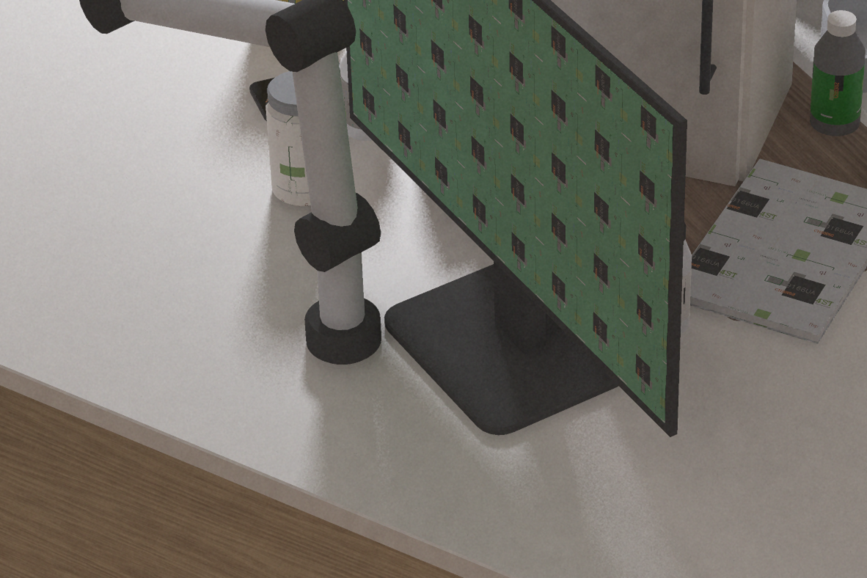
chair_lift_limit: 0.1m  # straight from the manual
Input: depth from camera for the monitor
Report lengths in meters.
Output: 3m
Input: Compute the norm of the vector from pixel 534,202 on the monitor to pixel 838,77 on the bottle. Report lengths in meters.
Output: 0.5m
